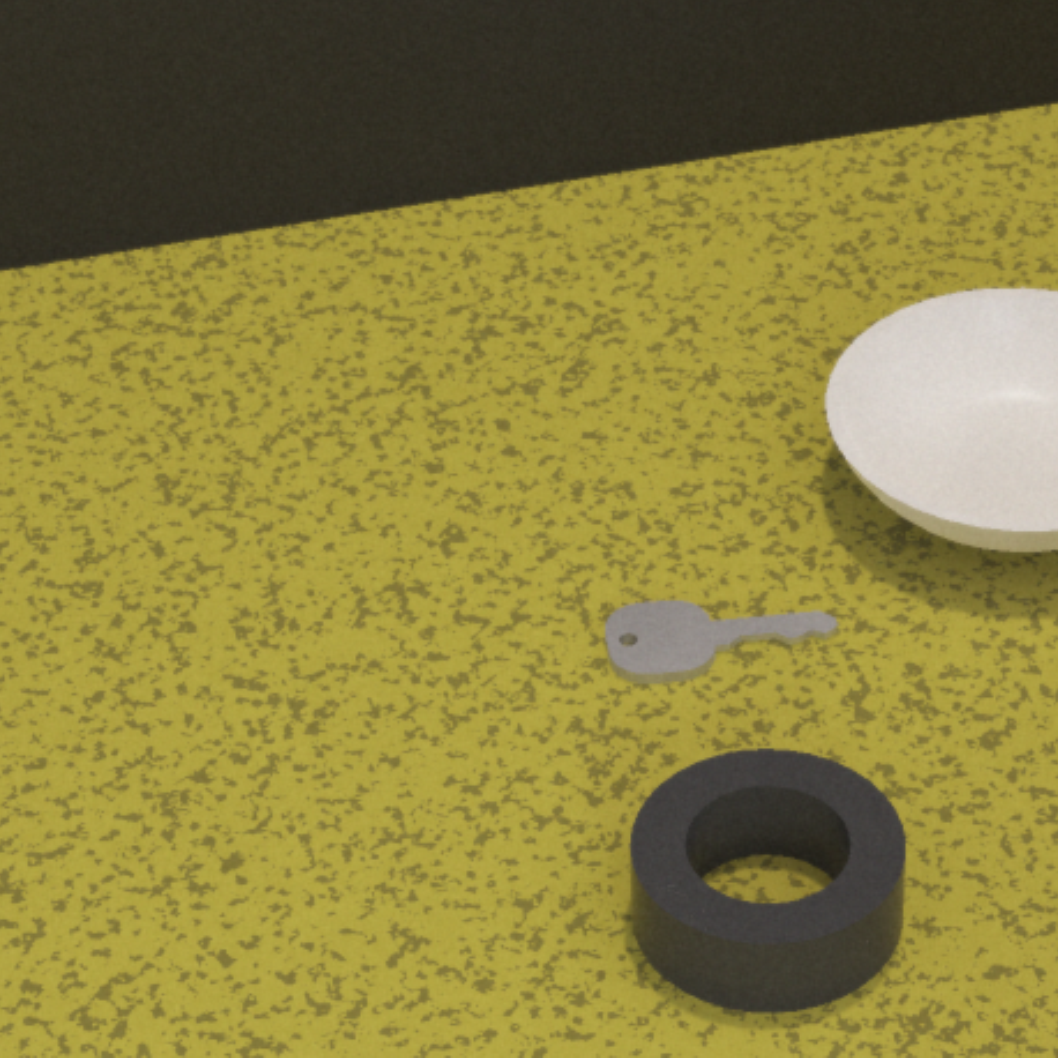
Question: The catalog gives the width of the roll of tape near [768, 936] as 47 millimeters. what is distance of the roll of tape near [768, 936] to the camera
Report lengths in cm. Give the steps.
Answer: Actual span ≈ 4.7 cm, as given
Edge pixels: (631, 881), (904, 881)
Span in the image = 904 - 631 = 273 px
Focal length ≈ 4210 px
Depth = focal length · actual span / span in the image = 4210 · 4.7 / 273 = 72.5 cm
